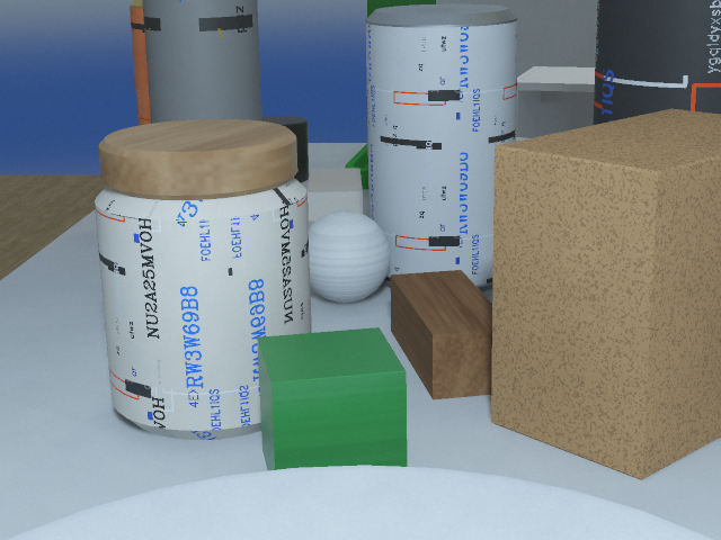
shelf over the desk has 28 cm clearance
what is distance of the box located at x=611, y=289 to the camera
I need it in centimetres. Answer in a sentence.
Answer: Relative to the camera, the box located at x=611, y=289 sits at a depth of 34.4 centimetres.
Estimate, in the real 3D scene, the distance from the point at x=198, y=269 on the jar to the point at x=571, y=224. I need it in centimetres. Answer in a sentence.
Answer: The point at x=198, y=269 on the jar and the point at x=571, y=224 are 11.3 centimetres apart.
